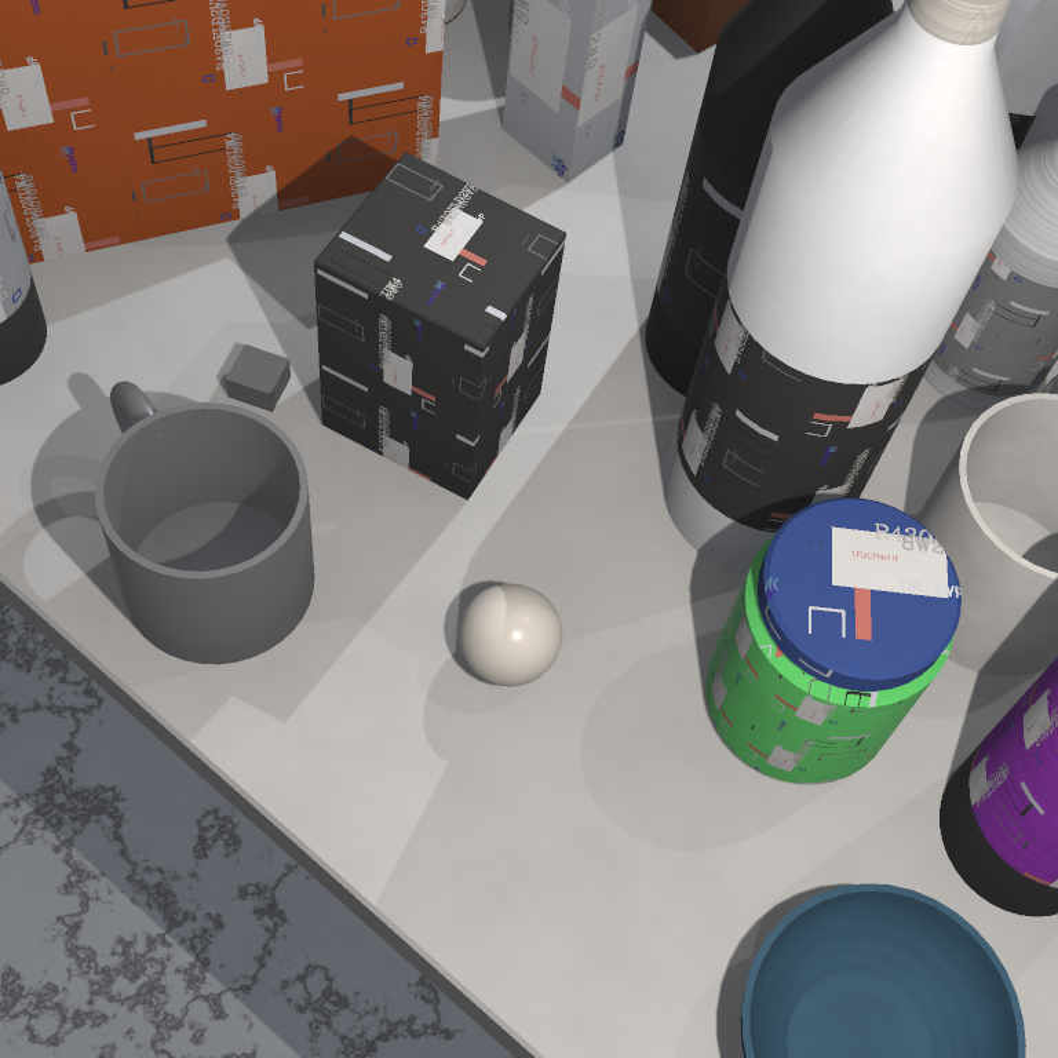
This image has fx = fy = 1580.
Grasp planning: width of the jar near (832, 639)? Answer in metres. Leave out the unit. 0.08
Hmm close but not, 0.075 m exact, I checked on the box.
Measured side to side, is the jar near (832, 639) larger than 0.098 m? no
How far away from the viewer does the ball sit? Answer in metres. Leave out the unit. 0.597
